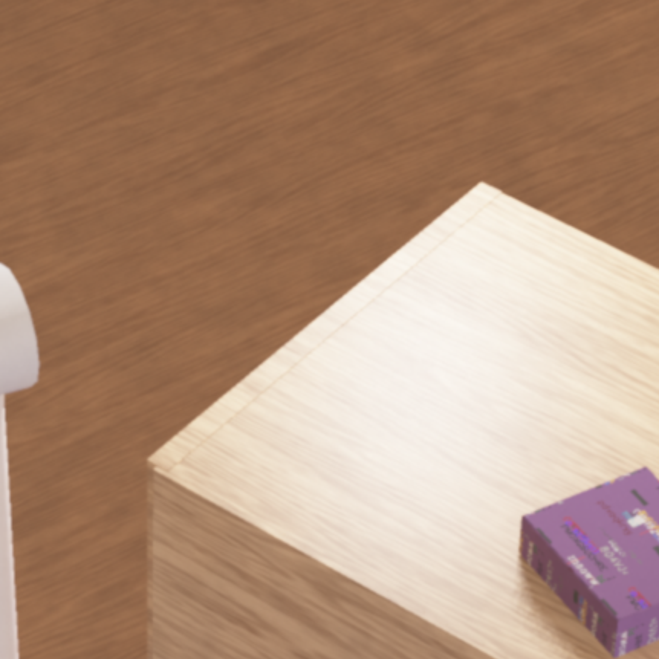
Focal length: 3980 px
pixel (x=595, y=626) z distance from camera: 1.95 m
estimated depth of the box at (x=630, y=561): 1.96 m
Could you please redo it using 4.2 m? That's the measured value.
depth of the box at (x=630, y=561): 4.2 m
